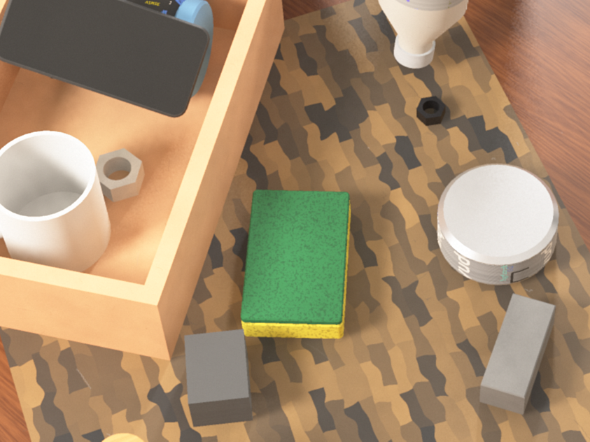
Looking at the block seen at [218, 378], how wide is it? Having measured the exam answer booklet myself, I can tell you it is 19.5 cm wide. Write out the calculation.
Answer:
Depth ≈ 118.7 cm
Edge pixels: (187, 380), (249, 375)
Apparent size = √((249 - 187)² + (380 - 375)²) = 62 px
Focal length ≈ 1800 px
True size = depth · apparent size / focal length = 118.7 · 62 / 1800 = 4.1 cm
